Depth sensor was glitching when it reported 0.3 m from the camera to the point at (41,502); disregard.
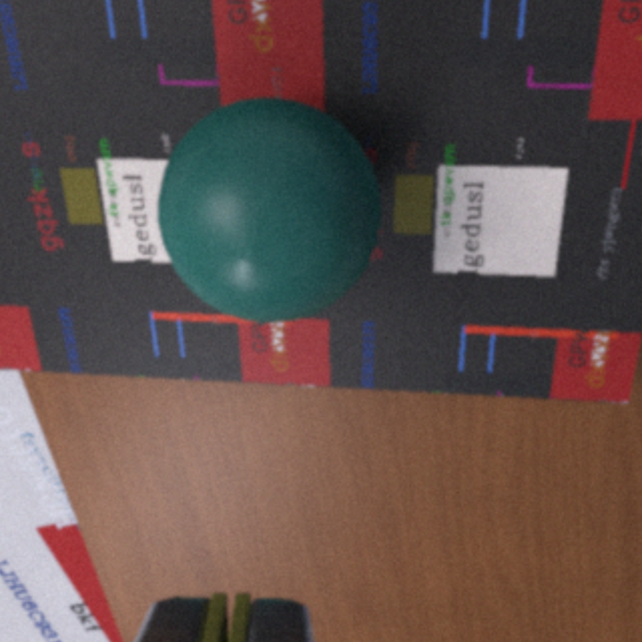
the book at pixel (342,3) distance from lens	0.218 m
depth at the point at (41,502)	0.356 m
